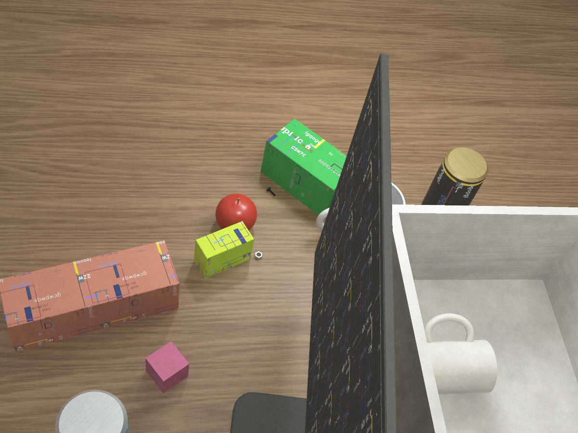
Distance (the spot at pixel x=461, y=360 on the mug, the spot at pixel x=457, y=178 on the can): 26.5 centimeters.
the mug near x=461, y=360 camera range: 90.9 centimeters.
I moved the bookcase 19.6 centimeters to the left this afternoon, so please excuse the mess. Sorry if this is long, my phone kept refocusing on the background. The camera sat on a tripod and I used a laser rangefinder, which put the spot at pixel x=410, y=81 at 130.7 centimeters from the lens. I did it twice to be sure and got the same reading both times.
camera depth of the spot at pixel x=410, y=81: 130.7 centimeters.
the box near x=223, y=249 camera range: 97.3 centimeters.
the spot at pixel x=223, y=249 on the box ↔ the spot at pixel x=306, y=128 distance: 24.7 centimeters.
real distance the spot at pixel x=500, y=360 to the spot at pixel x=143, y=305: 49.3 centimeters.
